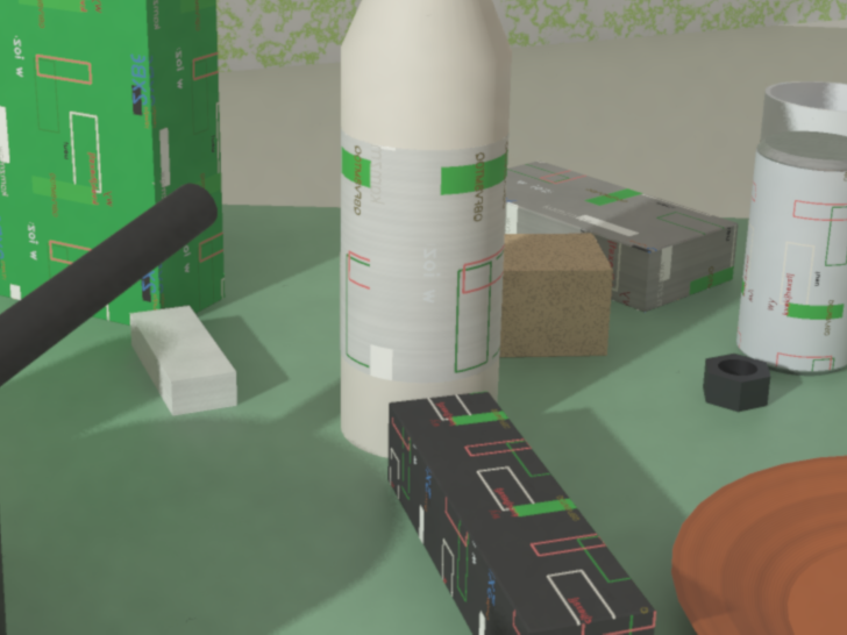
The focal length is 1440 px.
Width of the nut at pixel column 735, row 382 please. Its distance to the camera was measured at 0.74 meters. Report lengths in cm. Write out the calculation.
Distance from the camera ≈ 74.0 cm (from the question)
Endpoints: (704, 380), (769, 386)
Span in the image = √((769 − 704)² + (386 − 380)²) = 65 px
True span = distance from the camera × span in the image ÷ focal length = 74.0 × 65 ÷ 1440 = 3.3 cm
